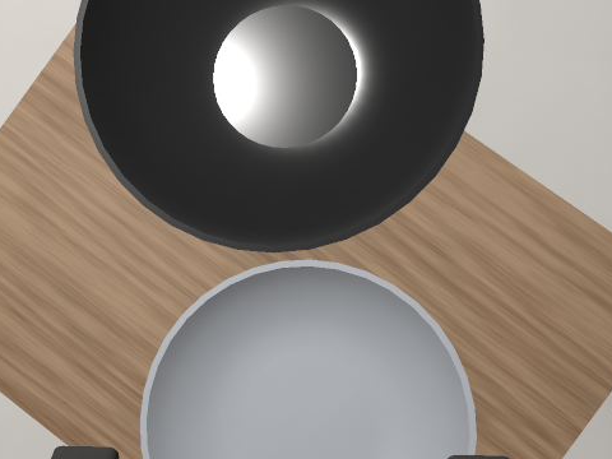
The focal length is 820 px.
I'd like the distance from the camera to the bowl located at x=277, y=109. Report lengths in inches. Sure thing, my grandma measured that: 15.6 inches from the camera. 15.6 inches
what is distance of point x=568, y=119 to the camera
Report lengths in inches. roughly 15.4 inches
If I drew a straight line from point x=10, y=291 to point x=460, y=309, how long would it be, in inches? roughly 8.7 inches
